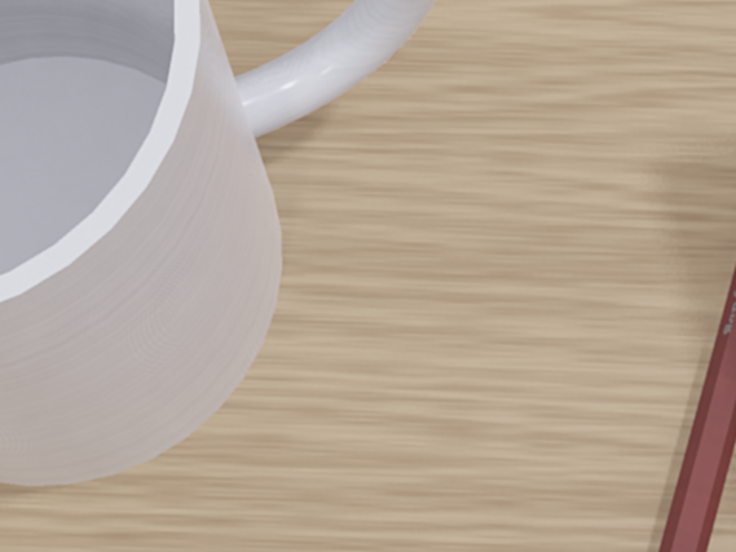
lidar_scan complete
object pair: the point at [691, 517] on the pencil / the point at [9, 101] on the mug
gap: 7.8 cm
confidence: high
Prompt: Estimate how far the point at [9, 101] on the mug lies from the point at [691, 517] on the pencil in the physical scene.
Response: 7.8 cm

